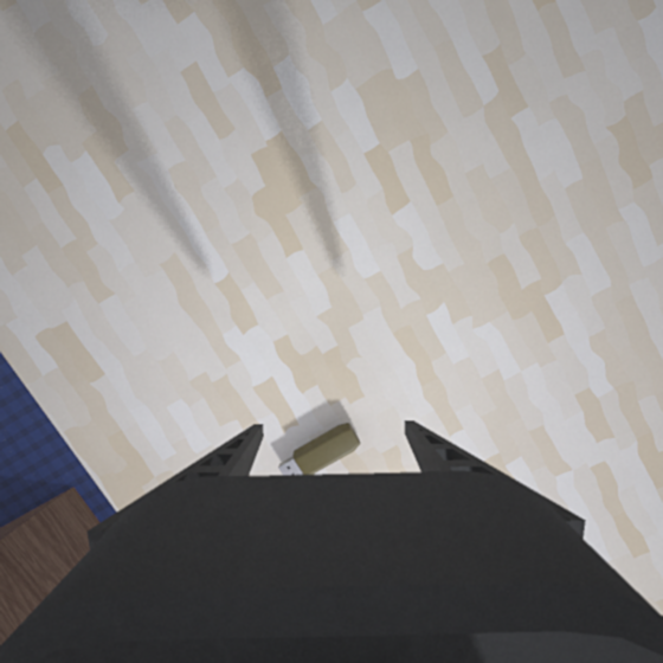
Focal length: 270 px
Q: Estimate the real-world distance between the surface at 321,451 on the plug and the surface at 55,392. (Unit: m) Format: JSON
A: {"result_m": 0.169}
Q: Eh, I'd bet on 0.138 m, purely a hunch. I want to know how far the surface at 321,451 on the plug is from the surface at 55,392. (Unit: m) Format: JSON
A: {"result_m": 0.169}
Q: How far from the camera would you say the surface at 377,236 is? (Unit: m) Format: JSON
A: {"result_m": 0.157}
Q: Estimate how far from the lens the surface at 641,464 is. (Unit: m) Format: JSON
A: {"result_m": 0.174}
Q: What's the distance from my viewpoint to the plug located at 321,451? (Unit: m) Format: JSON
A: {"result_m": 0.163}
